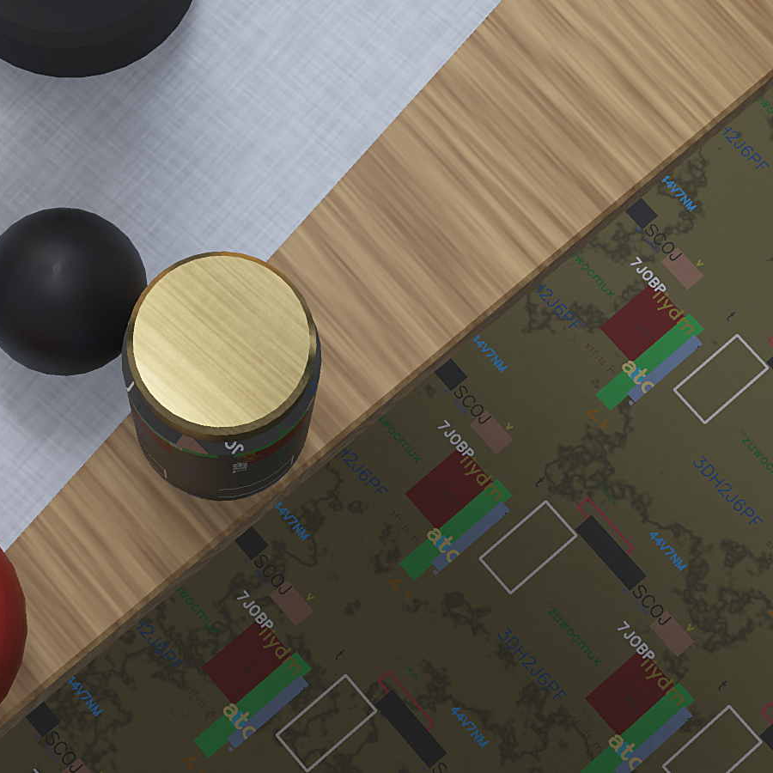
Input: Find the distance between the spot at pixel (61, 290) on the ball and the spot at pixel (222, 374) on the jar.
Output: ~84 millimeters
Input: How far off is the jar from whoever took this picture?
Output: ~549 millimeters
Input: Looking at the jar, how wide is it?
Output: ~60 millimeters
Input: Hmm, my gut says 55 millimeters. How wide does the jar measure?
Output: ~60 millimeters
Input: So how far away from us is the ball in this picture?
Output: ~608 millimeters
